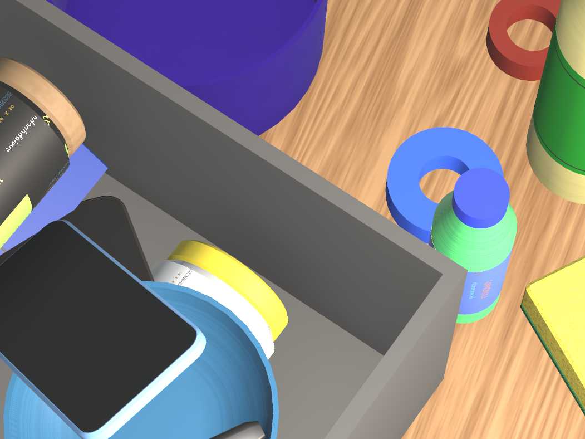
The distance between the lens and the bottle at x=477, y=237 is 45.7 inches.
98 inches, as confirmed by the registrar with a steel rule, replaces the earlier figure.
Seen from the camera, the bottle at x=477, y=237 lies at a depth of 98 inches.
